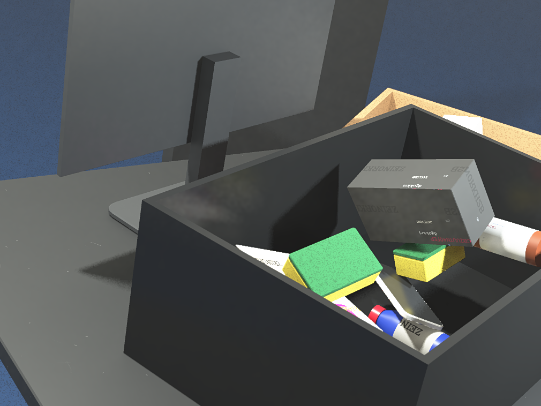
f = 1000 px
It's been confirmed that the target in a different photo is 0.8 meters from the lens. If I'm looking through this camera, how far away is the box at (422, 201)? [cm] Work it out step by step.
True span ≈ 11.8 cm
Opposite edges: (421, 159), (421, 243)
Apparent span = 243 − 159 = 84 px
Distance = focal length × true span ÷ apparent span = 1000 × 11.8 ÷ 84 = 140.5 cm
